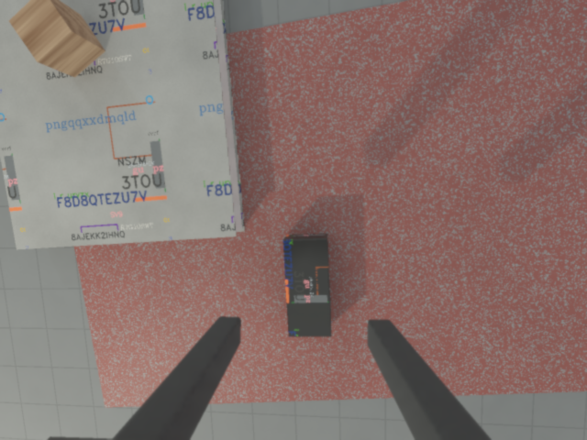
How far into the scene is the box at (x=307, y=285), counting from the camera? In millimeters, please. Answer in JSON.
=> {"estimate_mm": 202}
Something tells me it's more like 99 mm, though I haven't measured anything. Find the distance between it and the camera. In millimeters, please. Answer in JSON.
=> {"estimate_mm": 202}
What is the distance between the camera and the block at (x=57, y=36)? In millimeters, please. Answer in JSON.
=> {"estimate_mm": 172}
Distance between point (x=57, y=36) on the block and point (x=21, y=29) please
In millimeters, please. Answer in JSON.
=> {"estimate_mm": 21}
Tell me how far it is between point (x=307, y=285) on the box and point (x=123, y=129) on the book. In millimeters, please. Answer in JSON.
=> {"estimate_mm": 153}
